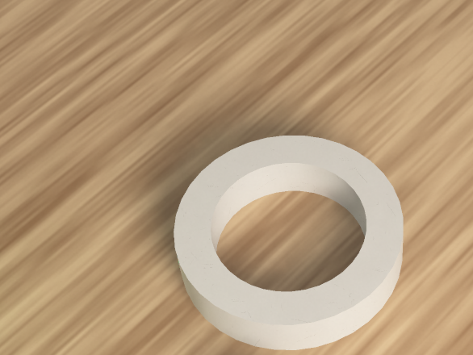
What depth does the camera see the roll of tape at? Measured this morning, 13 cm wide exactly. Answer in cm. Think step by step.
Real size ≈ 13.0 cm (your figure)
Edge pixels: (174, 242), (402, 242)
Size in pixels = 402 − 174 = 228 px
Focal length ≈ 1170 px
Depth = focal length × real size ÷ size in pixels = 1170 × 13.0 ÷ 228 = 66.7 cm
